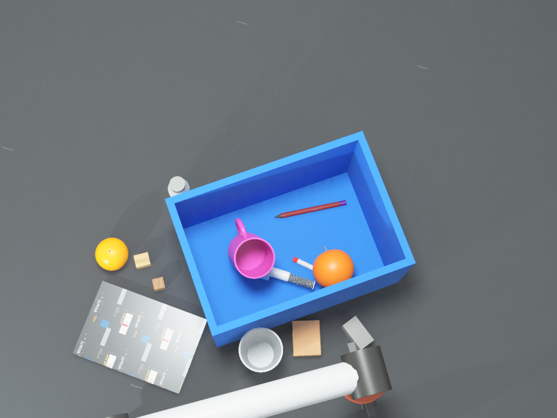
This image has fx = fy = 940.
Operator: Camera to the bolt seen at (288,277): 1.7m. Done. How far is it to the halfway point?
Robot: Going by the figure you gave, it's 0.85m.
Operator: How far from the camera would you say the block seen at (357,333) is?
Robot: That's 1.68m.
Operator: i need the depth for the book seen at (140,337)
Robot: It's 1.69m away.
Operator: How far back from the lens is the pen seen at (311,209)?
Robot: 1.75m.
